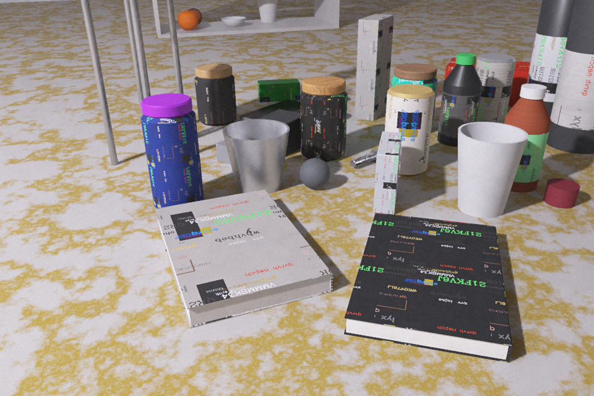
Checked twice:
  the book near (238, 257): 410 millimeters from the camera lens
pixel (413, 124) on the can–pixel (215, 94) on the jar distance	308 millimeters
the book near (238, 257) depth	410 millimeters
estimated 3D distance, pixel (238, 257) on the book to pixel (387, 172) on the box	170 millimeters
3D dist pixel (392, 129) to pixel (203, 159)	236 millimeters
